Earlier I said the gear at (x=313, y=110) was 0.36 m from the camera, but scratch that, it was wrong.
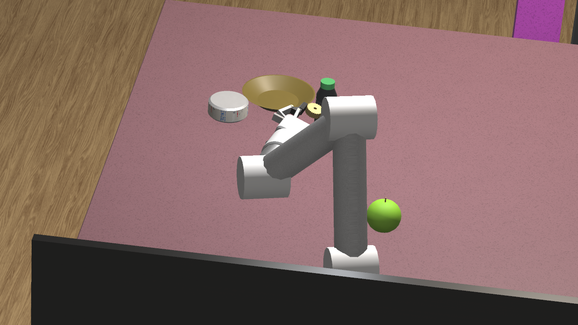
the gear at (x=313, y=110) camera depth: 4.24 m
